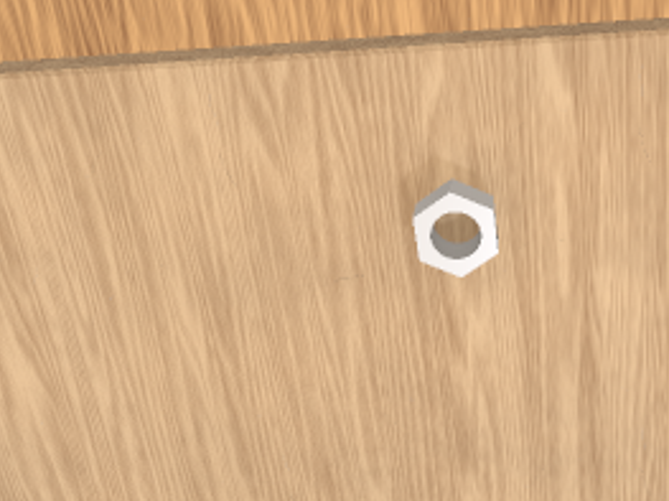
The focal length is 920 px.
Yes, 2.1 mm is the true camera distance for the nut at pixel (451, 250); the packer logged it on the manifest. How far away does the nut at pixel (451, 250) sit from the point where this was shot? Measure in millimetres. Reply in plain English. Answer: 2.1 mm can't be right. It looks like about 377 mm.
